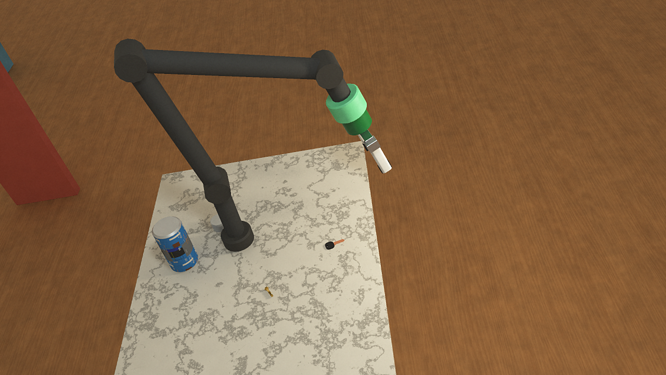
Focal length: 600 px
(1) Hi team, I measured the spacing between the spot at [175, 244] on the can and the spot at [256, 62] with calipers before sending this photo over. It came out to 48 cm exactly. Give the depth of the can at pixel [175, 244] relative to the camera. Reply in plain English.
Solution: The distance between the lens and the can at pixel [175, 244] is 140.3 cm.
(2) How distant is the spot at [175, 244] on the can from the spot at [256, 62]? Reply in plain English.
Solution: Between the spot at [175, 244] on the can and the spot at [256, 62], the distance is 48 cm.
